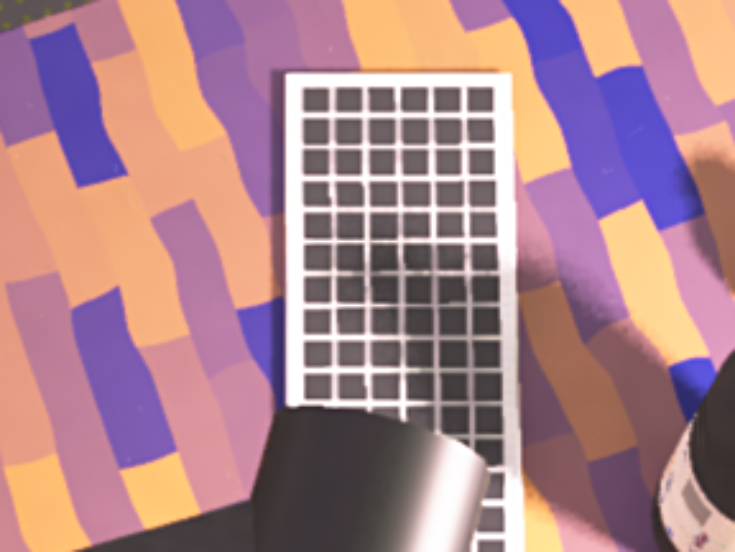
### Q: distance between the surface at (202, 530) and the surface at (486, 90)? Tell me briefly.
About 77.4 cm, straight-line.

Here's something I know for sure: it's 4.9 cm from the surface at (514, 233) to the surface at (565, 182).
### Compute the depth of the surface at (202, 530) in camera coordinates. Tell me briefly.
101.2 cm.

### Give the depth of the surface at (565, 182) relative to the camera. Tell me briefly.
176.2 cm.

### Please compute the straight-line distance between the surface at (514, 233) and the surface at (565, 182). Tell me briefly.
Straight line: 4.9 cm.

